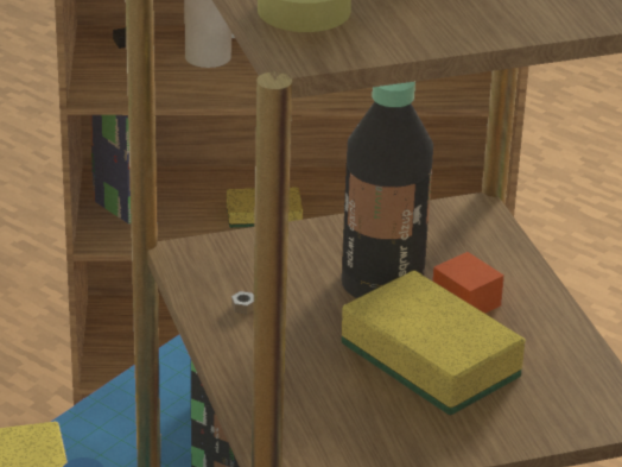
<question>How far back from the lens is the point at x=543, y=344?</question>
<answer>1.5 meters.</answer>
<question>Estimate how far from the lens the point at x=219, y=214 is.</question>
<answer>3.08 meters.</answer>
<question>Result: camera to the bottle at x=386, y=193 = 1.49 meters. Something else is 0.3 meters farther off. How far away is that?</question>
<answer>1.79 meters.</answer>
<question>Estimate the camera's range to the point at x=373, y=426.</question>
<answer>1.42 meters.</answer>
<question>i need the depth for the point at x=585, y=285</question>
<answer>3.85 meters.</answer>
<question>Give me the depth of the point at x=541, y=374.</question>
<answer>1.48 meters.</answer>
